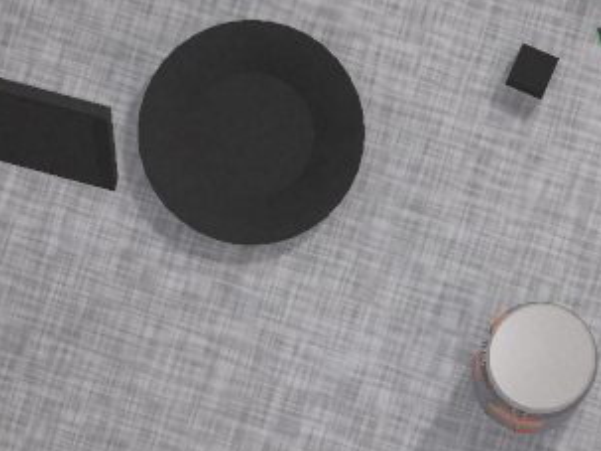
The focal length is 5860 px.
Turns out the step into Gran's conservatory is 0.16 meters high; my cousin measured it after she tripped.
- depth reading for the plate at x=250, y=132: 3.79 meters
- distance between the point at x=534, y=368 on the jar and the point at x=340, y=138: 0.23 meters
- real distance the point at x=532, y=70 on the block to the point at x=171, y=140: 0.24 meters
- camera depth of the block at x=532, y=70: 3.77 meters
